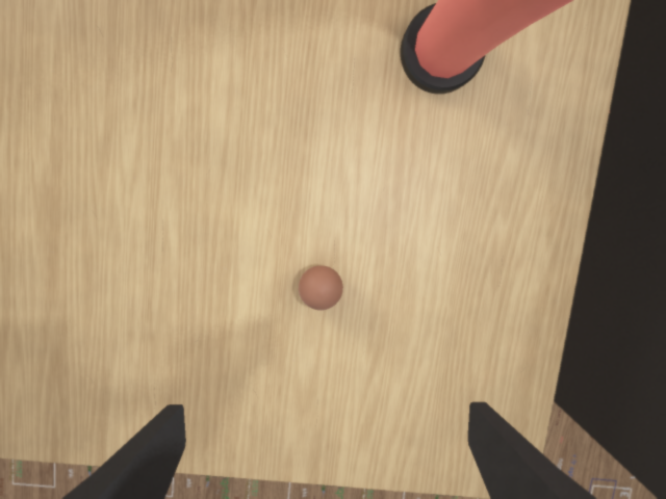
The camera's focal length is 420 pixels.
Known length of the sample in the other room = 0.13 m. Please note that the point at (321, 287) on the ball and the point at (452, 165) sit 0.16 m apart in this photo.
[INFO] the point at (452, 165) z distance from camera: 0.379 m.
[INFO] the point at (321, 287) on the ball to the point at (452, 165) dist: 0.16 m.
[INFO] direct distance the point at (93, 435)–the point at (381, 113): 0.407 m.
